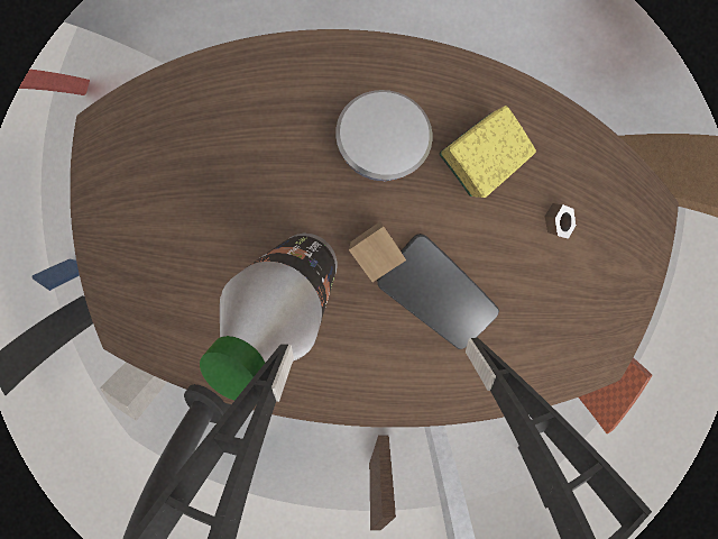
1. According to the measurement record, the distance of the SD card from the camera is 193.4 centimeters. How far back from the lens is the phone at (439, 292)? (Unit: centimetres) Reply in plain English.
That's 25.4 centimeters.
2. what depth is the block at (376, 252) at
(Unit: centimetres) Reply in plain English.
21.1 centimeters, roughly.
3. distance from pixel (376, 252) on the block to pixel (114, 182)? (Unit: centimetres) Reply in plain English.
41.1 centimeters or so.
